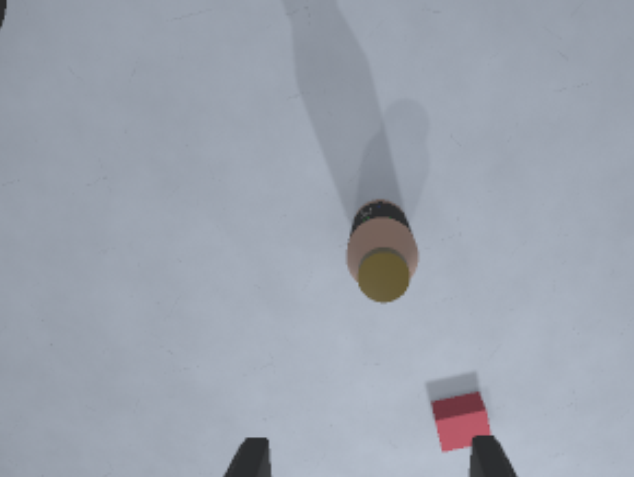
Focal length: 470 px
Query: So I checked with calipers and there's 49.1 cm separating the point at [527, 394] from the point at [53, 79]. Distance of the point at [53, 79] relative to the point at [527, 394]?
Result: 49.1 cm
